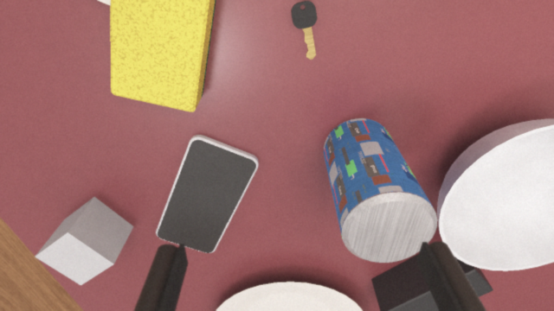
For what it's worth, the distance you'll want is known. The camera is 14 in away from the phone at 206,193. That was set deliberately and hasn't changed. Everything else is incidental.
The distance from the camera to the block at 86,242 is 13.1 in.
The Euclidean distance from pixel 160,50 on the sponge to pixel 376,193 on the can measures 7.3 in.
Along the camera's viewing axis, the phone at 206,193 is 14 in out.
